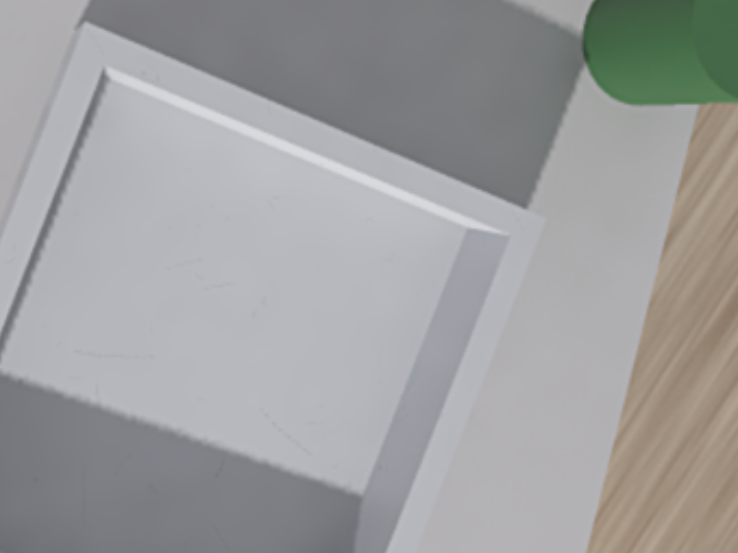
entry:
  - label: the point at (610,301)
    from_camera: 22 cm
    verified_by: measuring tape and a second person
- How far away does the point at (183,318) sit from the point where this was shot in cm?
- 19.3 cm
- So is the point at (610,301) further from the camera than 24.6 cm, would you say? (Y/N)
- N
